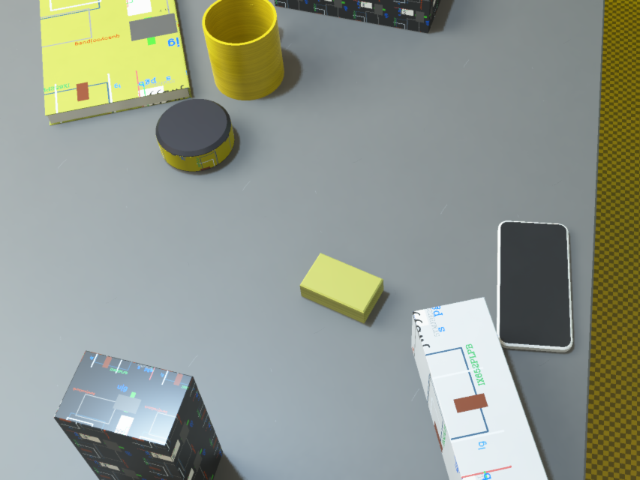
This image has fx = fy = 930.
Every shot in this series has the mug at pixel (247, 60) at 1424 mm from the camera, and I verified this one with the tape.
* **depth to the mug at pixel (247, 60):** 1424 mm.
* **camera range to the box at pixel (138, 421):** 958 mm.
